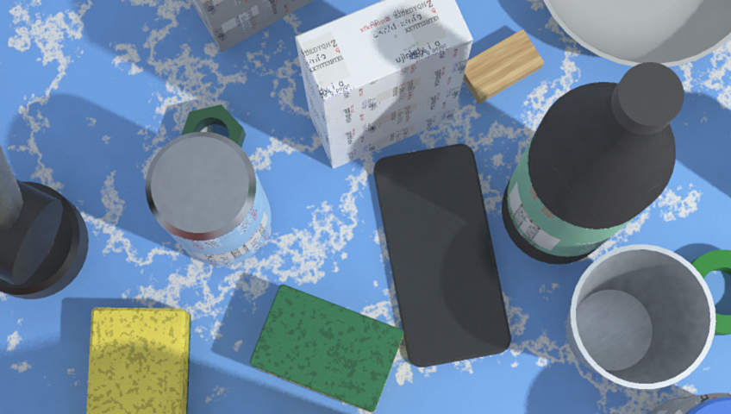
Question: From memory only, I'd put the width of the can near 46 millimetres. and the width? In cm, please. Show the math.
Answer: Depth ~ 76.0 cm
Edges: (172, 236), (249, 159)
Size in pixels = sqrt((249 - 172)**2 + (236 - 159)**2) = 109 px
Focal length ~ 1290 px
Real size = depth * size in pixels / focal length = 76.0 * 109 / 1290 = 6.4 cm
